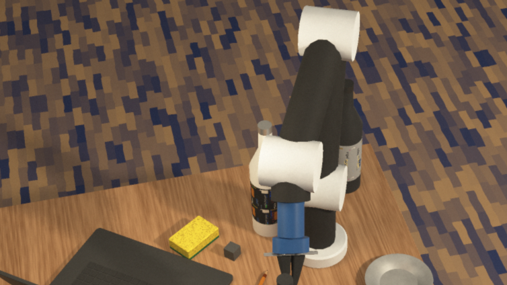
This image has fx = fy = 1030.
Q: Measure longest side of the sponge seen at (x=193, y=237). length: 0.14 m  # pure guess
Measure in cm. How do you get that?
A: Distance ≈ 232.1 cm
Edges: (176, 251), (211, 223)
Apparent size = √((211 - 176)² + (251 - 223)²) = 45 px
Real size = distance × apparent size / focal length = 232.1 × 45 / 1030 = 10.1 cm
